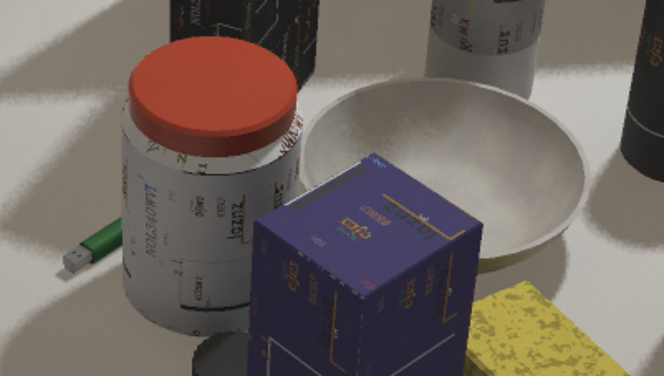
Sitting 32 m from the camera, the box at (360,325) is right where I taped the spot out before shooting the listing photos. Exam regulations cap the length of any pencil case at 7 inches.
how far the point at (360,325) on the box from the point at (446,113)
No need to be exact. 11 inches or so.
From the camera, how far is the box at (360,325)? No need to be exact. About 32 inches, going by the photo. Is 32 m a typo?
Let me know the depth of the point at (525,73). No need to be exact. It's roughly 44 inches from the lens.
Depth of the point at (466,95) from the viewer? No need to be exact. About 42 inches.
